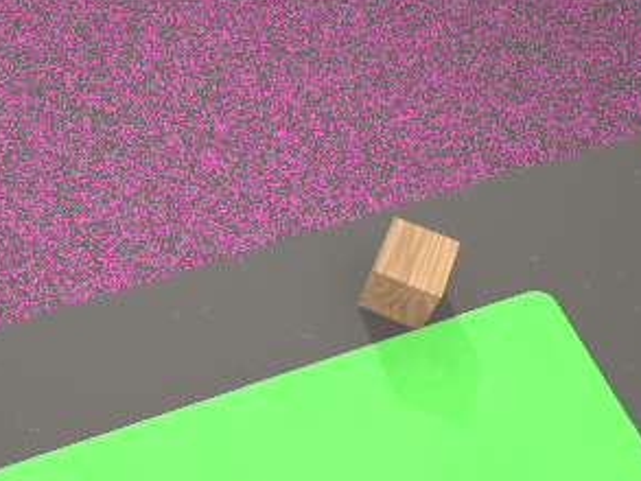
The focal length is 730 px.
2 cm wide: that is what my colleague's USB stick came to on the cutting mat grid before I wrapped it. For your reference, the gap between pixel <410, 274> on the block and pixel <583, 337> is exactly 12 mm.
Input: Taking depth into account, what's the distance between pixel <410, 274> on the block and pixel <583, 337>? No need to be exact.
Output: It looks closer to 12 cm, so I'd double-check that 12 mm.
